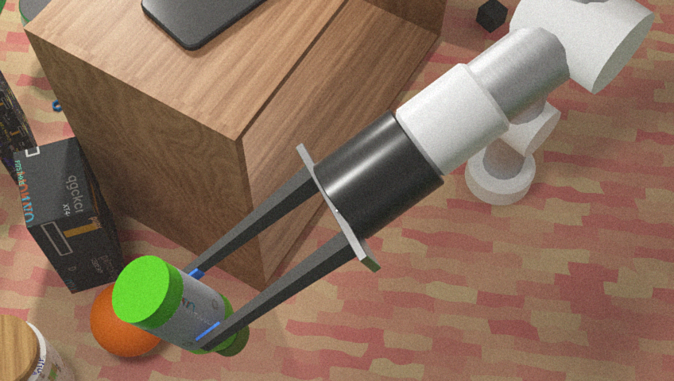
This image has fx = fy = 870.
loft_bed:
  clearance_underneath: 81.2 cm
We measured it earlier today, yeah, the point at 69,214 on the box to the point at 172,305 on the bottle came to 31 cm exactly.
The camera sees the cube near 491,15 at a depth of 108.9 cm.
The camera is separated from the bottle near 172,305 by 52.9 cm.
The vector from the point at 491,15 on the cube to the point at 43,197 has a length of 59.3 cm.
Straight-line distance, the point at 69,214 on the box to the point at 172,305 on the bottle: 31 cm.
